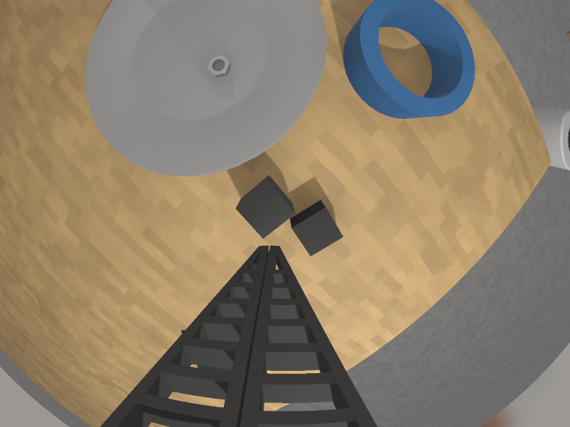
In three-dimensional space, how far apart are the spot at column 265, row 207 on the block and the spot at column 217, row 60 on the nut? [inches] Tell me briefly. They're about 4.9 in apart.
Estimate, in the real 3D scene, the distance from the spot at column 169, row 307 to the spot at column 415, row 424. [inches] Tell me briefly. They're about 107.2 in apart.
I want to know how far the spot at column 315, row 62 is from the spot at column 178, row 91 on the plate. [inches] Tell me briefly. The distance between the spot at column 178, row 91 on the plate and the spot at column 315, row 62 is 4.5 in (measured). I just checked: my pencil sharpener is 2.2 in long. The stated value is 4.5 in.
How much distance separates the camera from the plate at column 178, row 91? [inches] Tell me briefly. It's 7.4 in away.
